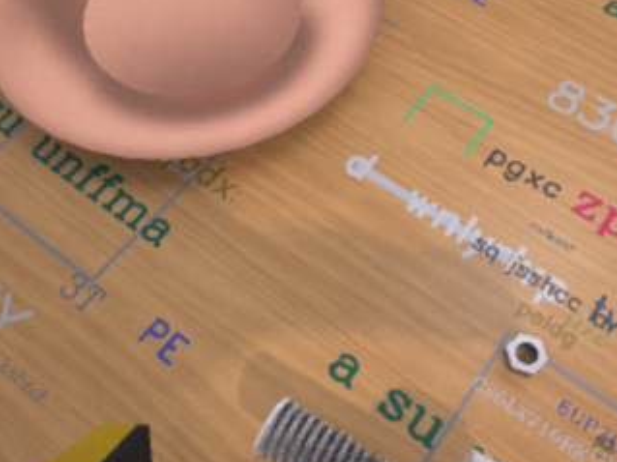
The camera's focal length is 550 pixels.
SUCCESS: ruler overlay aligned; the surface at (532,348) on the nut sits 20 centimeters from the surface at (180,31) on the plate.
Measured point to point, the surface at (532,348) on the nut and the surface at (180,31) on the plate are 20 centimeters apart.
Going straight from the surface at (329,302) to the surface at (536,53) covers 14.7 centimeters.
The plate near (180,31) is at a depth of 25.9 centimeters.
